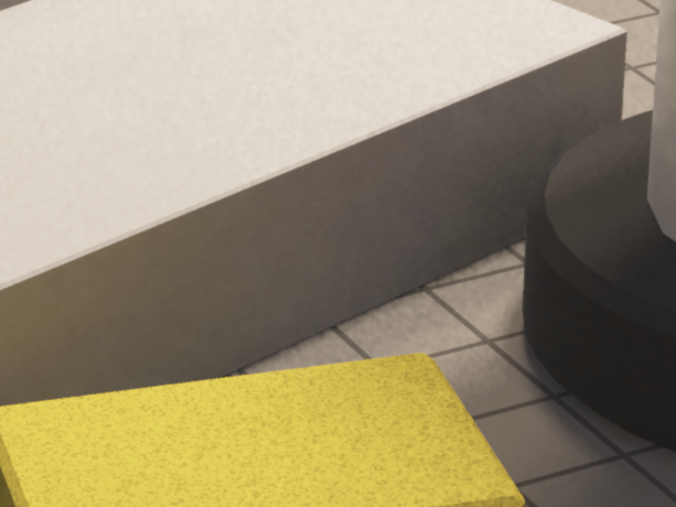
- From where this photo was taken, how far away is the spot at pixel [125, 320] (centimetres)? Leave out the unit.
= 72.7
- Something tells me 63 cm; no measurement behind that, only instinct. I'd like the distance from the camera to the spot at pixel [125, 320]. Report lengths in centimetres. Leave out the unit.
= 72.7
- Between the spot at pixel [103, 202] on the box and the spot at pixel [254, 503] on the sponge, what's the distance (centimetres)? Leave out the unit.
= 10.1
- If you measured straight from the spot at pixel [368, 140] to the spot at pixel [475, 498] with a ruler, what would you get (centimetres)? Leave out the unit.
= 12.9
